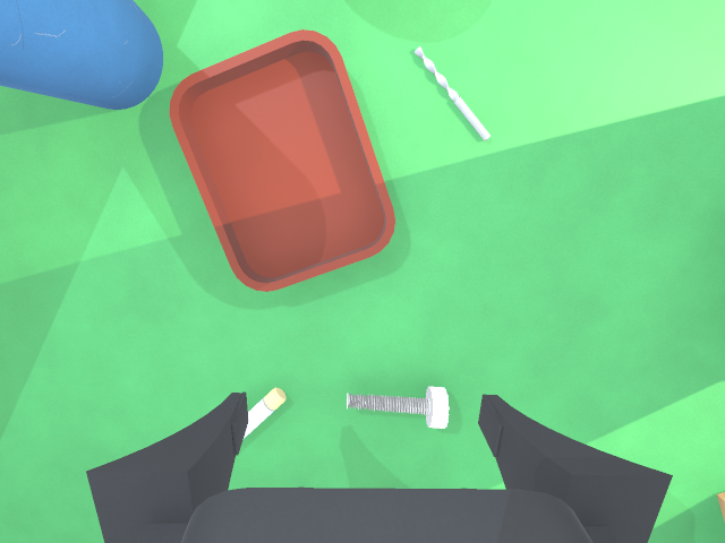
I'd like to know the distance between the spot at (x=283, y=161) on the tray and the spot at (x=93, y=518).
about 0.226 m

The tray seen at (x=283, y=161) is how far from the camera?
about 0.18 m

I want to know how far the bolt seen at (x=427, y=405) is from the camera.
about 0.193 m

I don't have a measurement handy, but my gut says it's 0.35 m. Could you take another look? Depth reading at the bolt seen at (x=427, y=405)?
about 0.193 m

